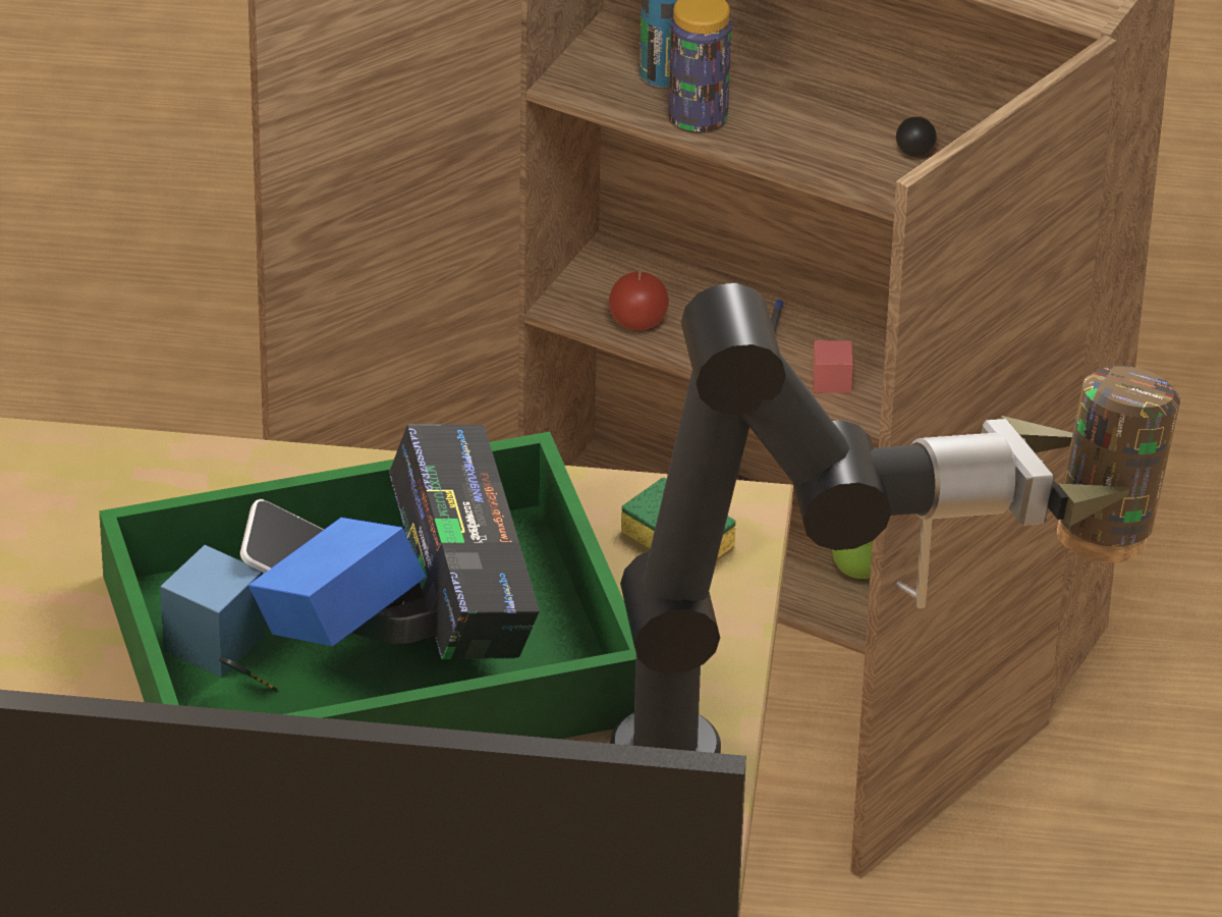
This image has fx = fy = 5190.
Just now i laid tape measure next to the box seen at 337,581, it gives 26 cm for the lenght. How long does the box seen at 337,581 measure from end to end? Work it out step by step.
Actual size = 26.0 cm (from the question)
Answer: 26.0 cm
